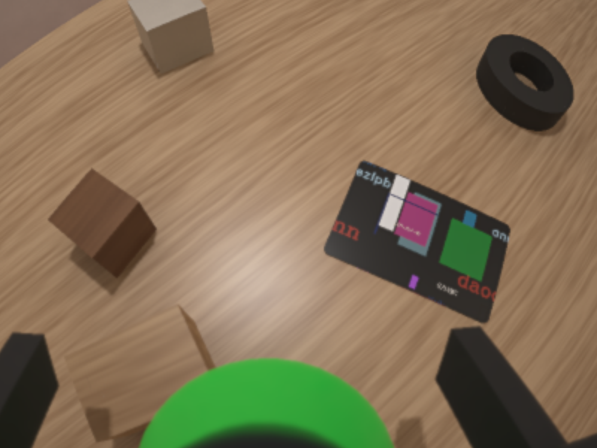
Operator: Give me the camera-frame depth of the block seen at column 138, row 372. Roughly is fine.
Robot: 5 inches
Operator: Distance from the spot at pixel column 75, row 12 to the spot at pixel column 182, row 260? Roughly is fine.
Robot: 19 inches
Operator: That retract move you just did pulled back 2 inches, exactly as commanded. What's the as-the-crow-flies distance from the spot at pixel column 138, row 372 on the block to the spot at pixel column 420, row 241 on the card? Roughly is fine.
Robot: 5 inches
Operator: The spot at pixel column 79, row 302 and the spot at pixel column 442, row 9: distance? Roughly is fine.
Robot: 12 inches
